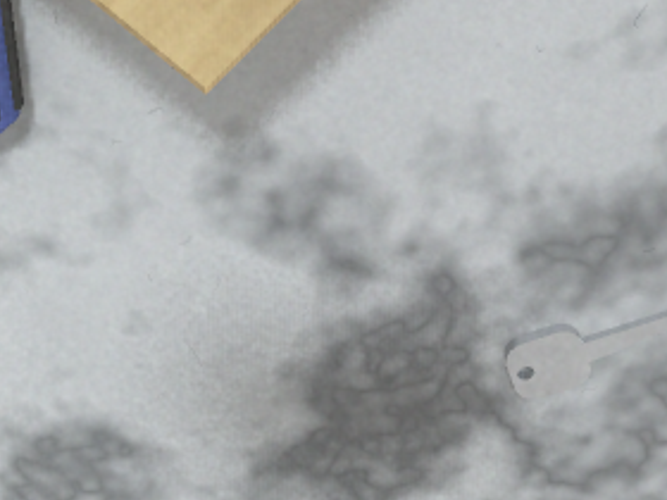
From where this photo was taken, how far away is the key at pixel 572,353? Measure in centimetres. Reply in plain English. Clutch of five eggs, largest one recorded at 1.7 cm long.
Roughly 33.1 cm.
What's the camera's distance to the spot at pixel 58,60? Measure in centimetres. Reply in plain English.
Estimated at 28 cm.
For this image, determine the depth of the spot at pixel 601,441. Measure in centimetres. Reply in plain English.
I'd say 35.3 cm.
